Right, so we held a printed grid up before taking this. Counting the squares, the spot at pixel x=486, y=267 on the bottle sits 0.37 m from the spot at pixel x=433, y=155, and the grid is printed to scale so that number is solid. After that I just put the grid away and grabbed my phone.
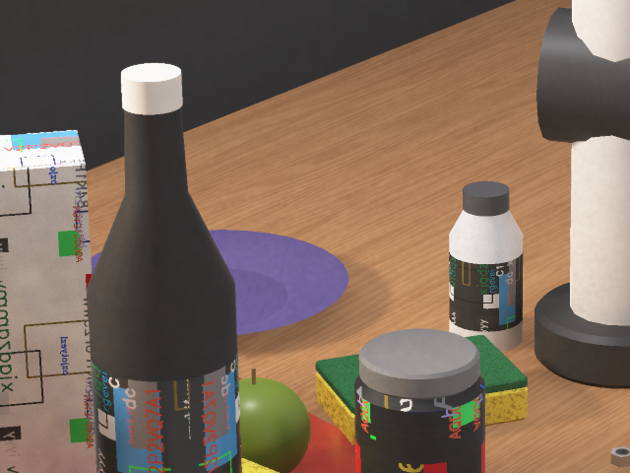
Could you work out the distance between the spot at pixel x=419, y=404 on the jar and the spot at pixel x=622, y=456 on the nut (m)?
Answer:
Approximately 0.17 m.
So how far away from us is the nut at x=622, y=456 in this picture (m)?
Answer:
Approximately 1.55 m.
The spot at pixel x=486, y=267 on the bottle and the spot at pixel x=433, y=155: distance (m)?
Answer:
0.37 m.
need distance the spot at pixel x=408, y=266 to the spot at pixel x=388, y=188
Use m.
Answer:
Approximately 0.15 m.
